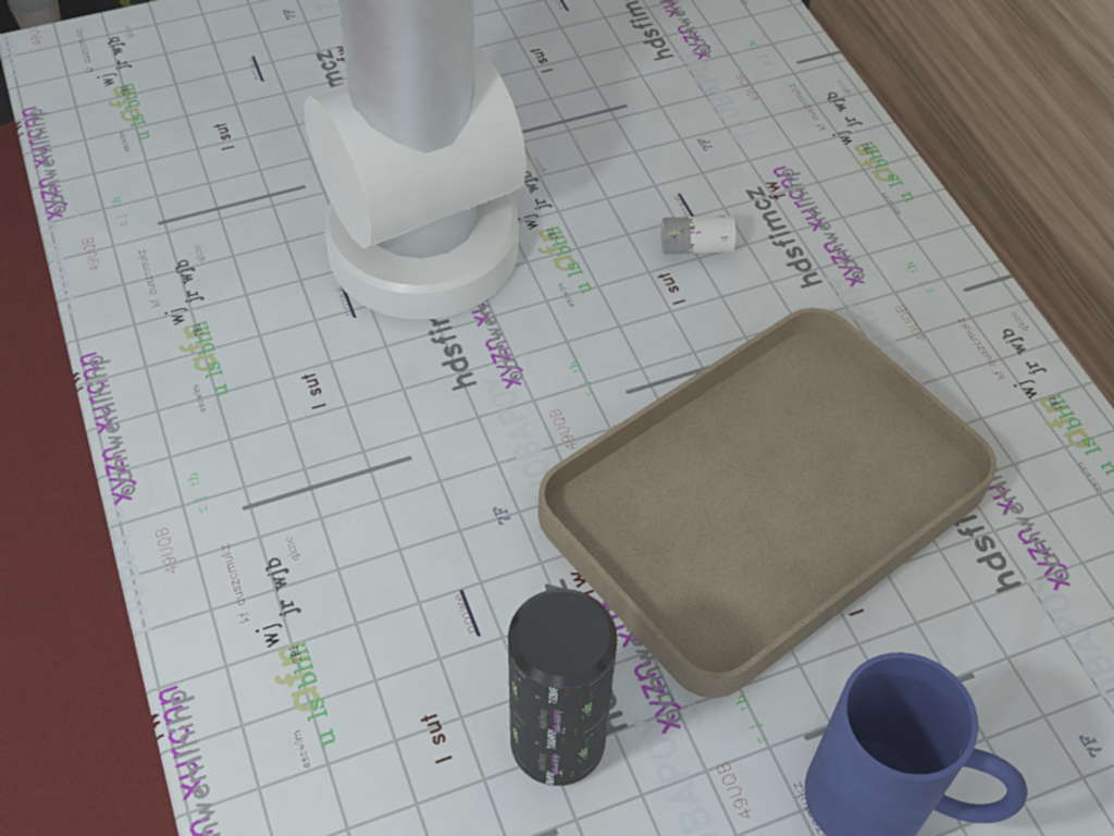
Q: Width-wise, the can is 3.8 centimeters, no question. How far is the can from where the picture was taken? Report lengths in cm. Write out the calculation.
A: Actual span = 3.8 cm (given)
Opposite edges: (509, 687), (611, 687)
Span in the image = 611 - 509 = 102 px
Focal length ≈ 1370 px
Distance from the camera = focal length × actual span / span in the image = 1370 × 3.8 / 102 = 51.0 cm
